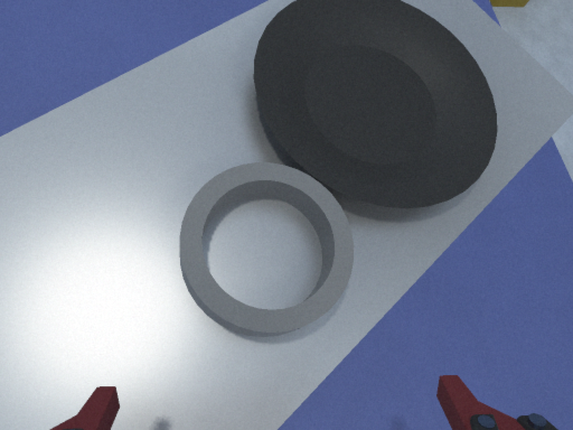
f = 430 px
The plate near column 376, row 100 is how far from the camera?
32.2 cm
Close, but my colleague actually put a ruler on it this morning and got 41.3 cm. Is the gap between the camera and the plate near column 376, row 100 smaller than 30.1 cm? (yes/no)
no
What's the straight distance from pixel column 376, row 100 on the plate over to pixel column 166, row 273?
25.3 cm
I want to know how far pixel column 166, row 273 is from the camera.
31.5 cm
